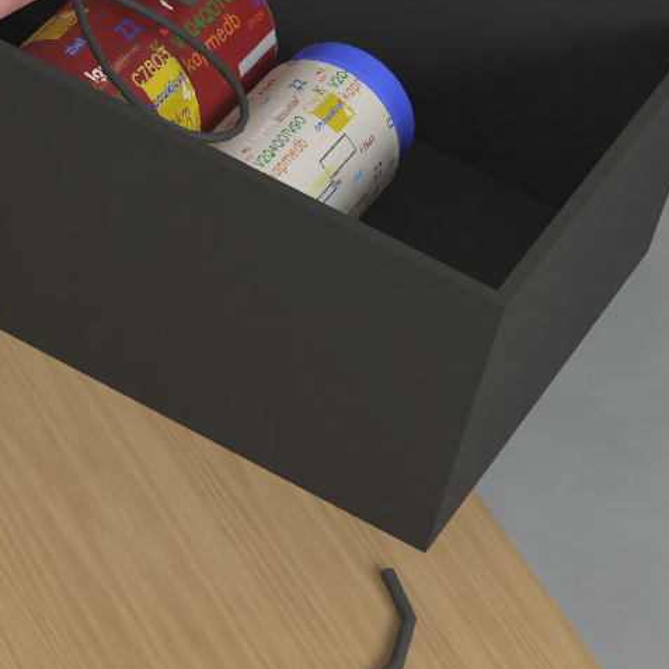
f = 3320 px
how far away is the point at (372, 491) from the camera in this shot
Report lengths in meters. approx. 1.151 m
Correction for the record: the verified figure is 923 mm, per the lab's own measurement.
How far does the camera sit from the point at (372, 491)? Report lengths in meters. 0.923 m
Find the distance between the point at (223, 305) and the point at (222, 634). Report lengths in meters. approx. 0.091 m
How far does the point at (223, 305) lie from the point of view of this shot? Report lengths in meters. approx. 0.909 m
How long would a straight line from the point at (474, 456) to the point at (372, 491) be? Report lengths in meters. approx. 0.03 m
